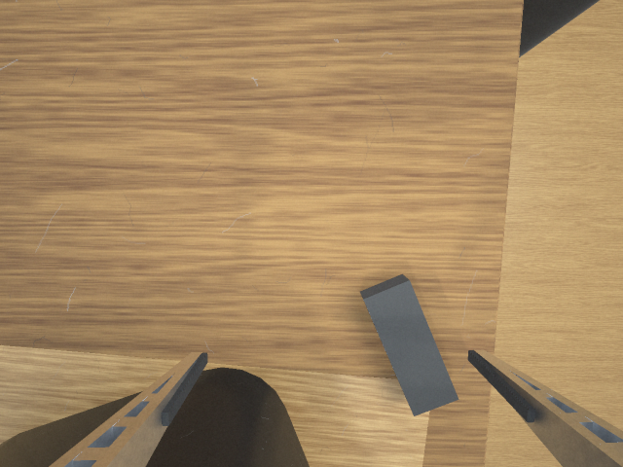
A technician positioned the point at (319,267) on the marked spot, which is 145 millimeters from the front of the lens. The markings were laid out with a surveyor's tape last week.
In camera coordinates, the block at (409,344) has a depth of 136 millimeters.
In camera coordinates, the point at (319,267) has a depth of 145 millimeters.
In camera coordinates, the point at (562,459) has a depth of 71 millimeters.
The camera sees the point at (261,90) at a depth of 136 millimeters.
